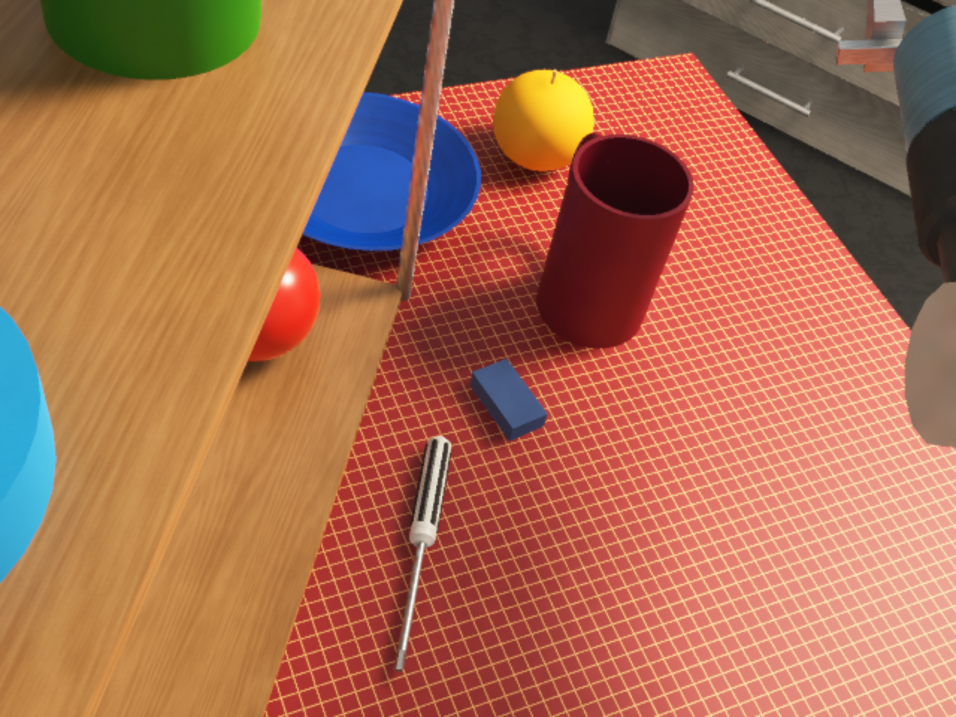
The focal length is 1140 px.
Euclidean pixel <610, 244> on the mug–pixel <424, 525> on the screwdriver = 18.7 centimeters
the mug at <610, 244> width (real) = 6.8 centimeters
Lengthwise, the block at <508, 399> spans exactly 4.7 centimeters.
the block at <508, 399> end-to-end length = 4.7 centimeters
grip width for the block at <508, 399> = 2.7 centimeters
